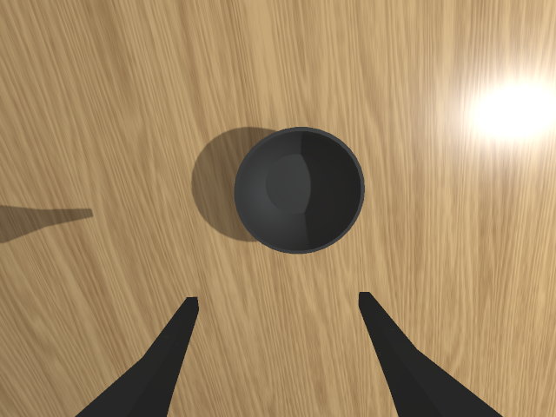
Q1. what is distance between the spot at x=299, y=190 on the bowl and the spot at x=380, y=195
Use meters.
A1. 0.076 m

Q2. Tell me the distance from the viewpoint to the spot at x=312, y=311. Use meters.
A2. 0.307 m

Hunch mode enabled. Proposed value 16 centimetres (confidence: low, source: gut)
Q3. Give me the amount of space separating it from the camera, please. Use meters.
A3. 0.307 m

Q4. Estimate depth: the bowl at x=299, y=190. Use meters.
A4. 0.263 m

